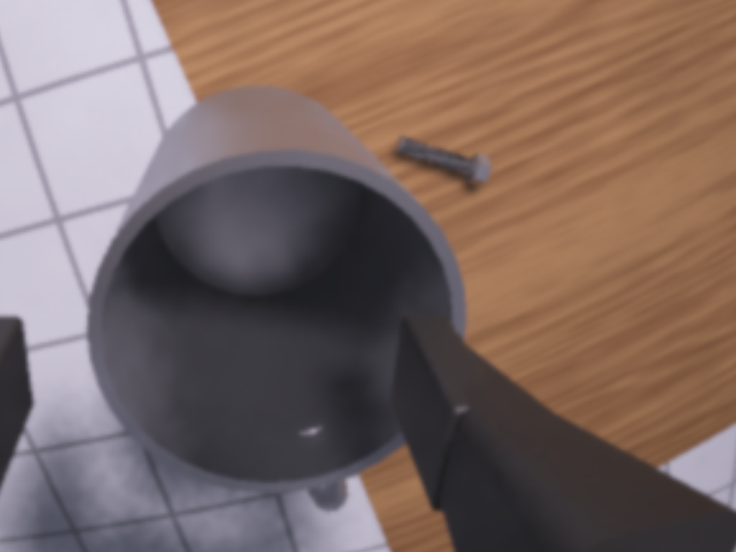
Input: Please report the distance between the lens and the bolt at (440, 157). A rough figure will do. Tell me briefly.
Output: About 24 cm from the camera.
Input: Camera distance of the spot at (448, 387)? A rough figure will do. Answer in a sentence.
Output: Its depth is about 11 cm.
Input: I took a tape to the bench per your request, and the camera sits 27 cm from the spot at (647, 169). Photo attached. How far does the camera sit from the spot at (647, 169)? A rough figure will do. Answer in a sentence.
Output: It's 27 cm.
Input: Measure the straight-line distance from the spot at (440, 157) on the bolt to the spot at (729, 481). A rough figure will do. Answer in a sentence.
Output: It comes to 26 cm.
